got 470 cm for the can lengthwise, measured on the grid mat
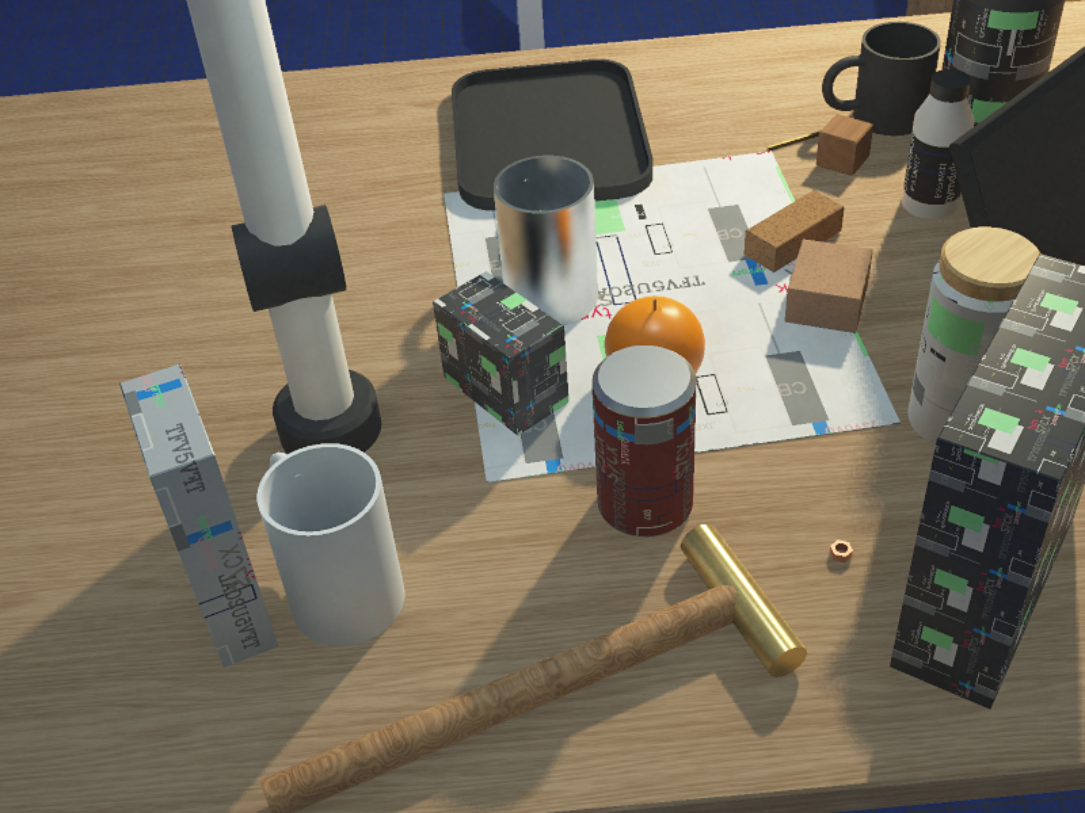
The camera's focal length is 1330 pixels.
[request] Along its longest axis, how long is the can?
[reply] 470 cm can't be right. It looks like about 13.1 cm.
